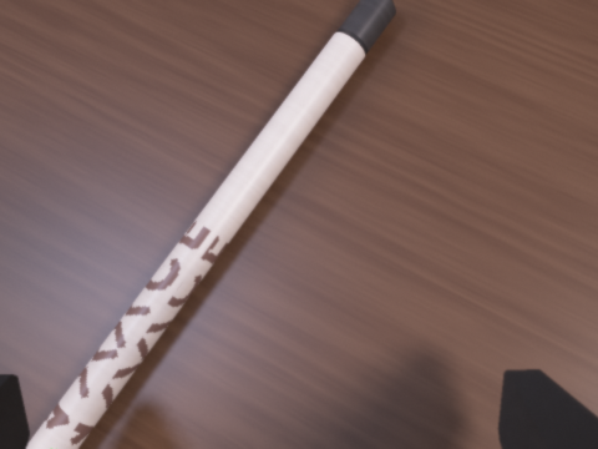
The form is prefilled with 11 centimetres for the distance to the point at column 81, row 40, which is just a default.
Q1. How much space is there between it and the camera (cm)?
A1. That's 13.1 centimetres.

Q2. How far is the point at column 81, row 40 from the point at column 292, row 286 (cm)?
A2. 6.8 centimetres or so.

